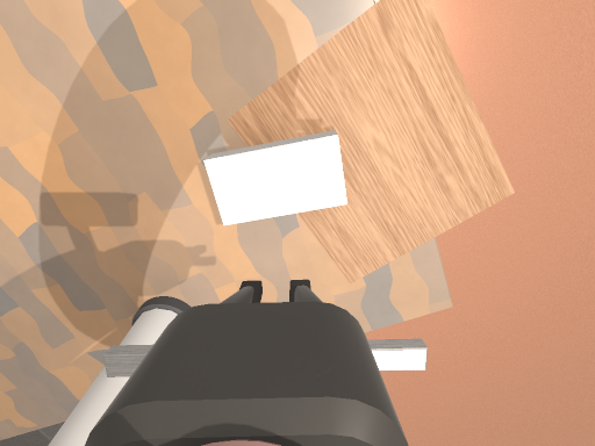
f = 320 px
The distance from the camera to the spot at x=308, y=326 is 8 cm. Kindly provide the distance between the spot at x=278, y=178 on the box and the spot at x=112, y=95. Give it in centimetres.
20.1 cm
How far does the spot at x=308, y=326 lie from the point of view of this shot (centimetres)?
8 cm
